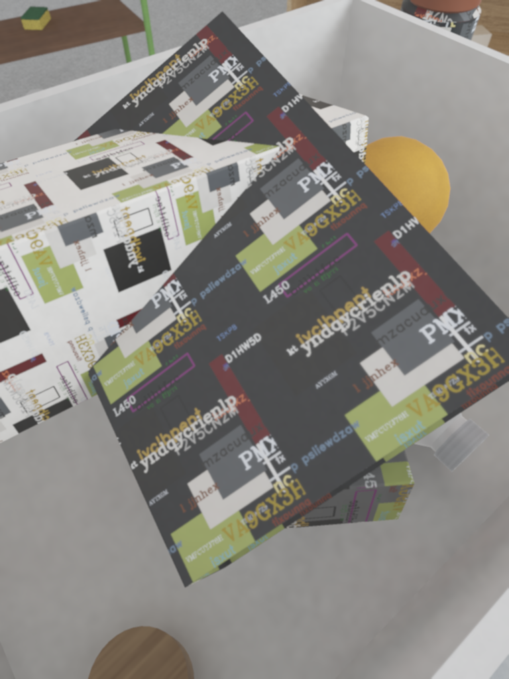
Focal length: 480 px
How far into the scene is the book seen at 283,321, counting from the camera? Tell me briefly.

The book seen at 283,321 sits about 16.1cm away.

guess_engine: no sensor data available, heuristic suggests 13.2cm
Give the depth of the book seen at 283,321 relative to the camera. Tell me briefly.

The camera is 16.1cm from the book seen at 283,321.

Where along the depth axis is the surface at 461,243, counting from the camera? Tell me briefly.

About 36.4cm.

